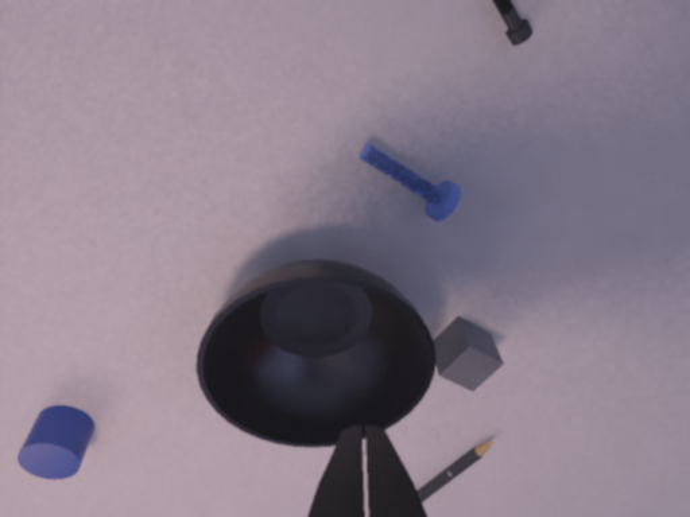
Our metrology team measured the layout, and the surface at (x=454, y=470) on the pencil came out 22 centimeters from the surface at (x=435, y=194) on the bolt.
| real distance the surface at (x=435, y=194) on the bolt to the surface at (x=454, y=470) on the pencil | 22 centimeters |
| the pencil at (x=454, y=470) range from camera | 37.1 centimeters |
